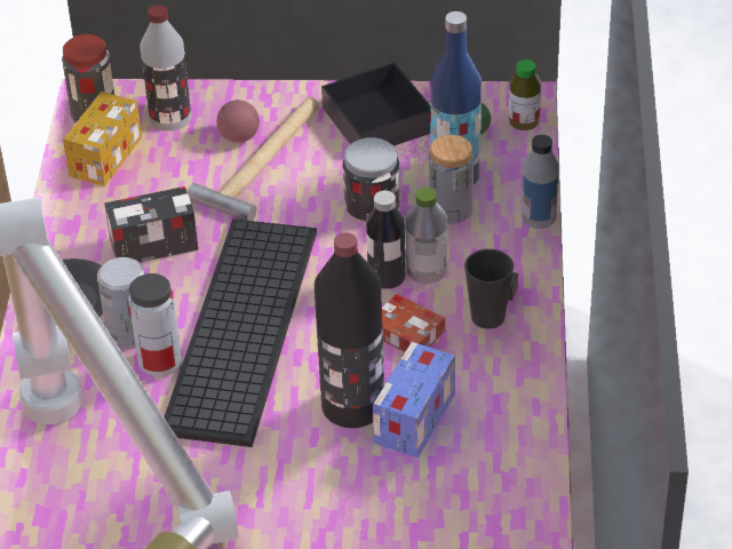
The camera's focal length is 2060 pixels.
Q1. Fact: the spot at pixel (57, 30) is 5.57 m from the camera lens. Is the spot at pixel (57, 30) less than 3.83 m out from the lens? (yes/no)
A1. no

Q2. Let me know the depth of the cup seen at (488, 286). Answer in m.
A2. 3.49

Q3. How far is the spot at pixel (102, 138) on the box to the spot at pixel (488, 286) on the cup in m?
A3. 0.82

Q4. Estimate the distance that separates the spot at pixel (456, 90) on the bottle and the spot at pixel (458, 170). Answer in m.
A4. 0.14

